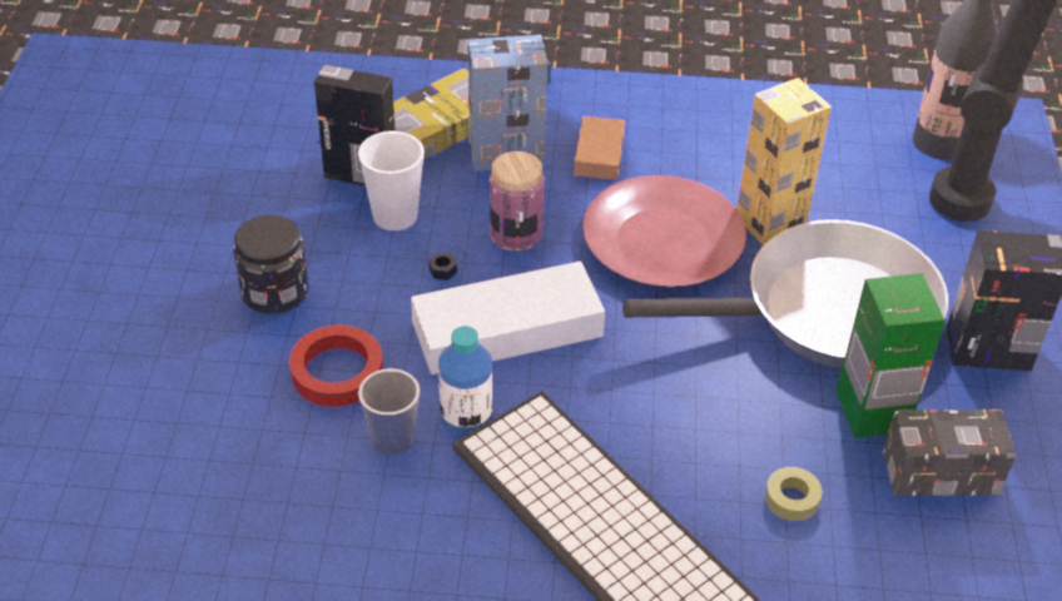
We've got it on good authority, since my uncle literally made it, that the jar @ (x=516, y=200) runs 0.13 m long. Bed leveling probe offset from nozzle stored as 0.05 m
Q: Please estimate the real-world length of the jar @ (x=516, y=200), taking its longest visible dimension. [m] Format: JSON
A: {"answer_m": 0.13}
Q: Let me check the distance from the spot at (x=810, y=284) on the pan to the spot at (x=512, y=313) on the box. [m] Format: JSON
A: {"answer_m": 0.4}
